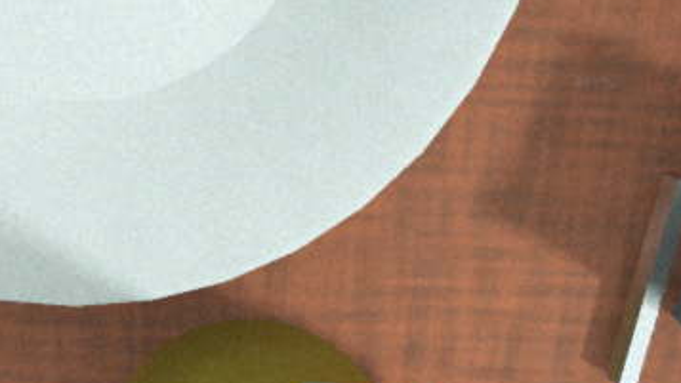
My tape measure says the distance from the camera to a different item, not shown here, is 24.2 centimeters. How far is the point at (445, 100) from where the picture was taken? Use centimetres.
19.2 centimetres

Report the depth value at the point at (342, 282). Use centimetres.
22.8 centimetres

